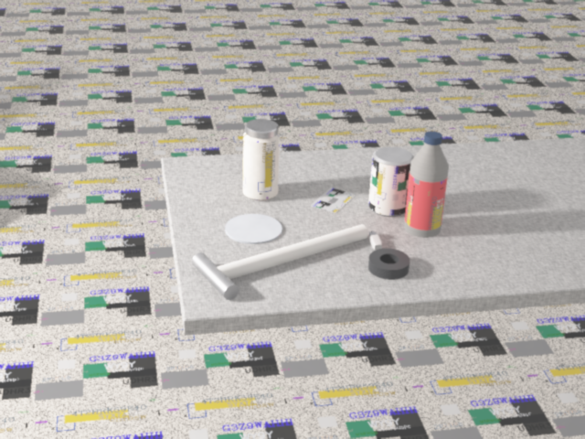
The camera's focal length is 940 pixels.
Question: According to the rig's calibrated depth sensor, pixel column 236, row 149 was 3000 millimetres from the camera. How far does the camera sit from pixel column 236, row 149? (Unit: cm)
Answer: 300 centimetres

